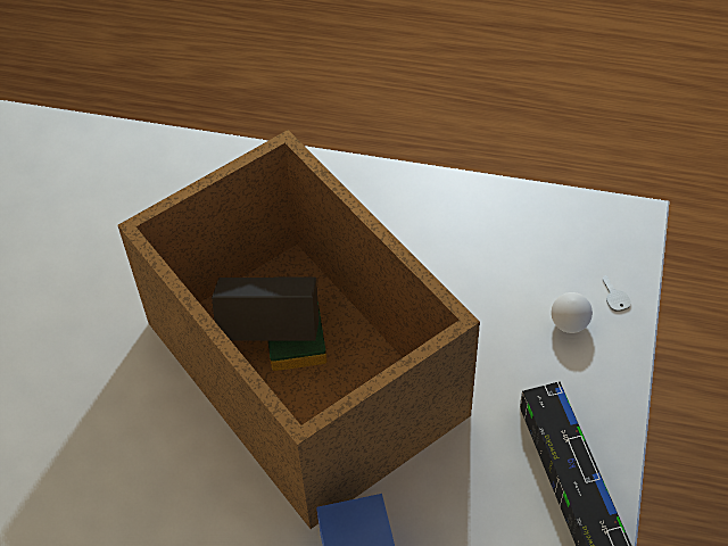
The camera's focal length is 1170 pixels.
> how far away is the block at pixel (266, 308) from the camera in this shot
1169 mm
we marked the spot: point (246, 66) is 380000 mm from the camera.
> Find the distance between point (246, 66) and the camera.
About 2371 mm, going by the photo. Is 380000 mm a typo?
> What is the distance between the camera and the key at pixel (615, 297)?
1258 mm
